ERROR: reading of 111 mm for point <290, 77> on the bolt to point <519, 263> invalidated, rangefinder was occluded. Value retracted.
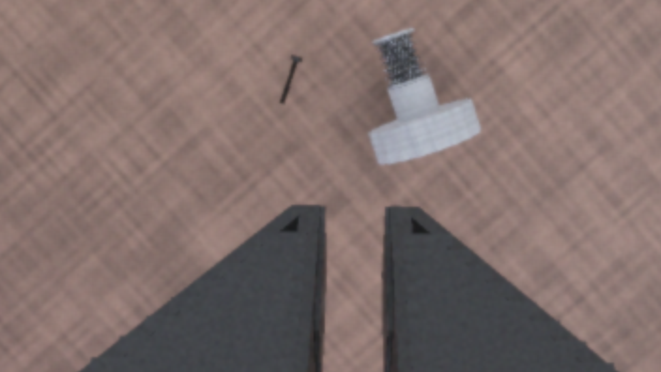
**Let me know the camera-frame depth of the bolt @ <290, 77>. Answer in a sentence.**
The bolt @ <290, 77> sits about 379 mm away.

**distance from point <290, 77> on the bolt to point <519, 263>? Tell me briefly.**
Somewhere around 141 mm.

